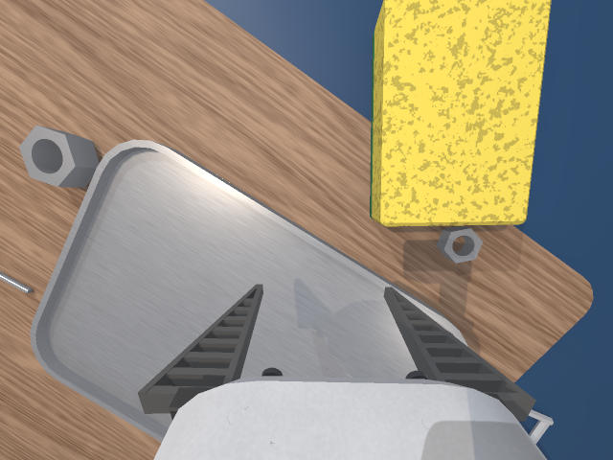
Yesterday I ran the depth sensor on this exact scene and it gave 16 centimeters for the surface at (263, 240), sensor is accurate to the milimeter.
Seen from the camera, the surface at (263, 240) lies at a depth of 16 centimeters.
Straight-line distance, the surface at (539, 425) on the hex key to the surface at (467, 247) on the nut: 14 centimeters.
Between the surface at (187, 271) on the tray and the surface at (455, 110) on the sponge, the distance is 19 centimeters.
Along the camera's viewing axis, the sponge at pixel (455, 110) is 11 centimeters out.
